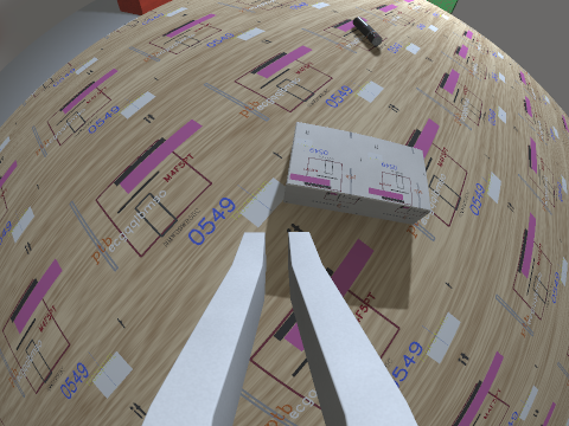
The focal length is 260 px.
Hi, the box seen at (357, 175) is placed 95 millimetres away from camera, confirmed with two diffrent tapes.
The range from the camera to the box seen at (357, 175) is 95 millimetres.
